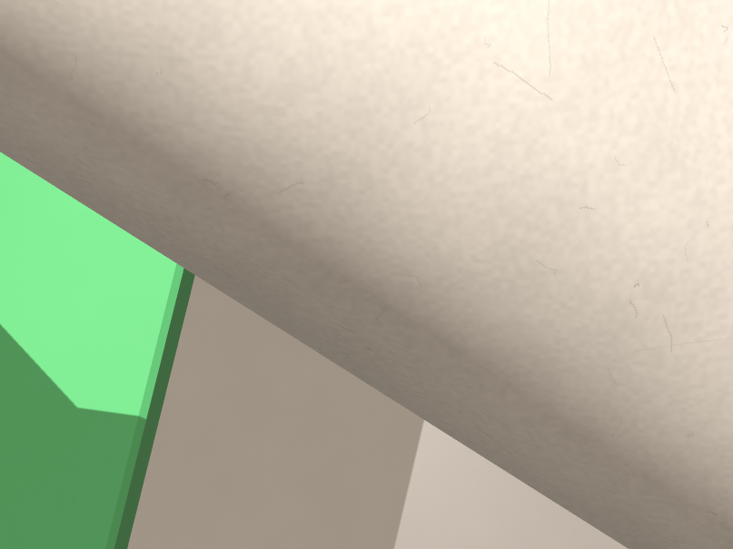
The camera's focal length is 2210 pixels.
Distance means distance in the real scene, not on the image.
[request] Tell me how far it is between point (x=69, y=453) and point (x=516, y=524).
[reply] 0.892 m
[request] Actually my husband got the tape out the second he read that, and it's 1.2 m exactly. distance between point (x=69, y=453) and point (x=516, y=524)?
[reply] 1.2 m
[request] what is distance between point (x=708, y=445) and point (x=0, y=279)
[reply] 0.581 m
